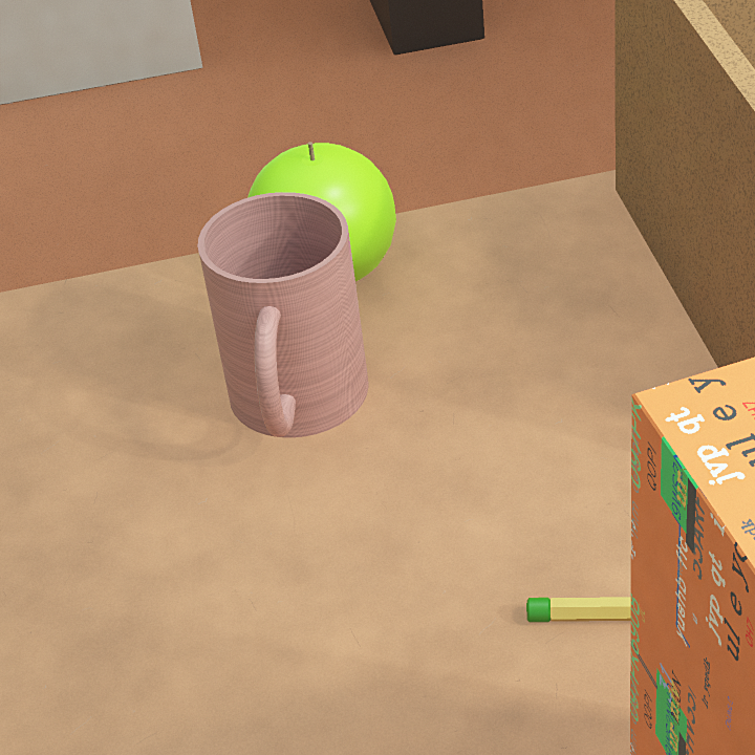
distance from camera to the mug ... 79.8 cm
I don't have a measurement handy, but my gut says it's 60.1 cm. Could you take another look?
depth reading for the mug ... 79.8 cm
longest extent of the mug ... 12 cm
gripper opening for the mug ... 6.9 cm
